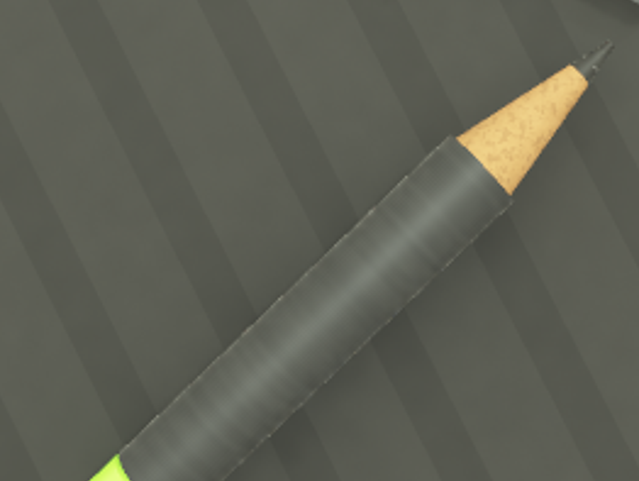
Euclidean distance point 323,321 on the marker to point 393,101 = 4.3cm
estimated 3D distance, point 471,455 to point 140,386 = 6cm
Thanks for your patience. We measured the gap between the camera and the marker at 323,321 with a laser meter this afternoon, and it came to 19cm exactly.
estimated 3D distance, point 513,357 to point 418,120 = 4.5cm
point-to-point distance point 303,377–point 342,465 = 2.2cm
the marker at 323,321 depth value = 19cm
